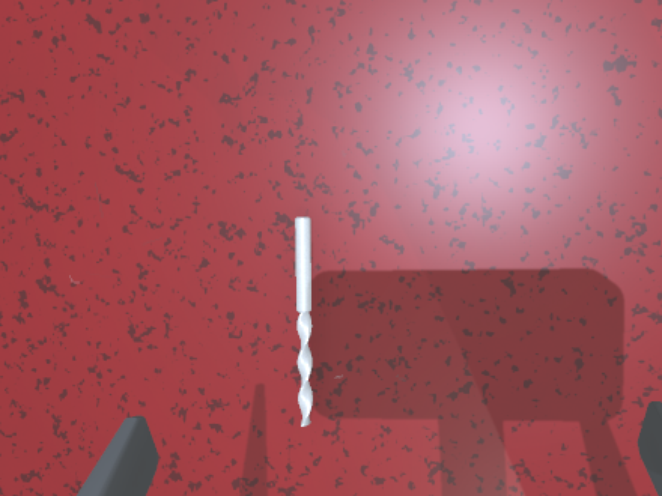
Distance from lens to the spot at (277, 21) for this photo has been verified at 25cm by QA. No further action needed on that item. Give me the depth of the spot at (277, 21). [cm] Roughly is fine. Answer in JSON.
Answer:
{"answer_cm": 25}
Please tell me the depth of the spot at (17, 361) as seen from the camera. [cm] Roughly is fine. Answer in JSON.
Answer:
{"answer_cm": 30}
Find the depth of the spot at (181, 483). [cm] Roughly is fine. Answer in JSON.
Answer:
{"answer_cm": 28}
